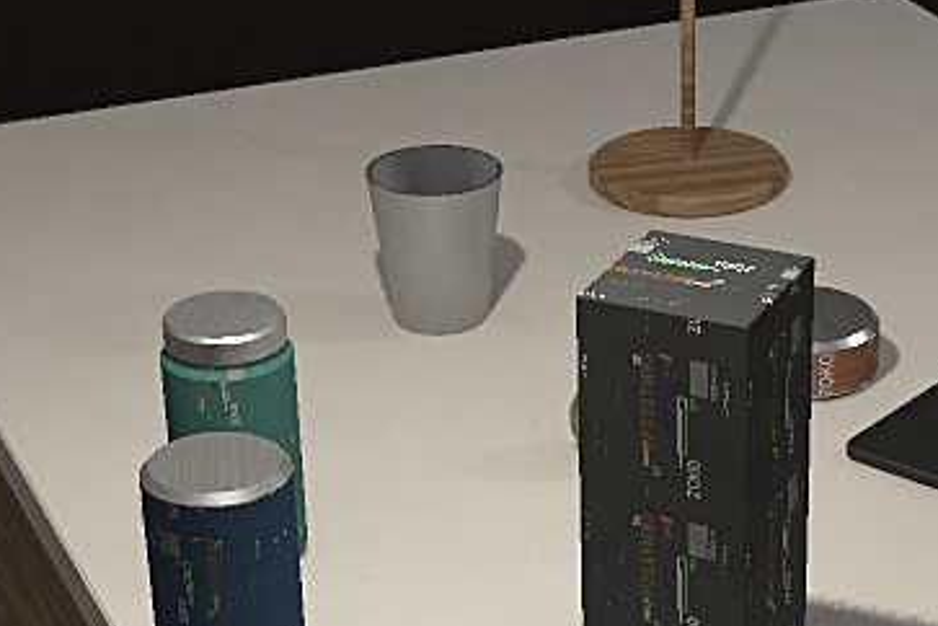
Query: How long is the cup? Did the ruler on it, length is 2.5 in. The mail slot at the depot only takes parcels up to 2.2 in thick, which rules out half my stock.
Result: 2.5 in
